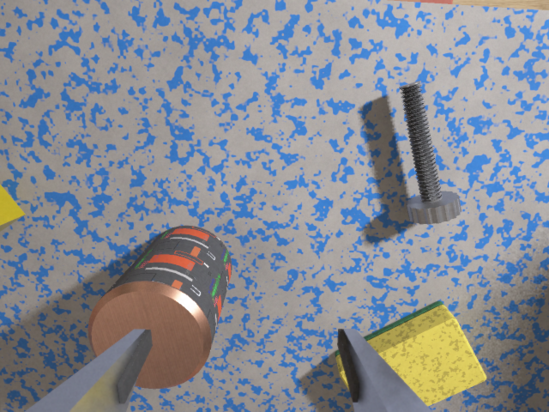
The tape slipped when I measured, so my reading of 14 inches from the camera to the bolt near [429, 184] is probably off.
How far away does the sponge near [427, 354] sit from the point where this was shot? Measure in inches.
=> It's 12 inches away.
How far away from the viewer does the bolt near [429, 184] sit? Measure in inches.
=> 11 inches from the camera.
